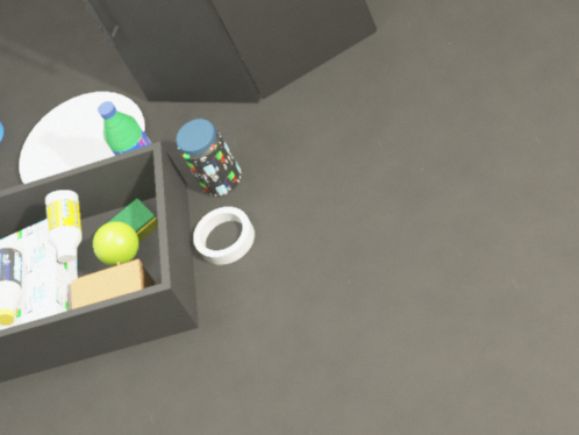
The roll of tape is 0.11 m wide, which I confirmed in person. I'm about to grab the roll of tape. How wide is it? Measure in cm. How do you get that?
Actual size = 11.0 cm (from the question)
Answer: 11.0 cm
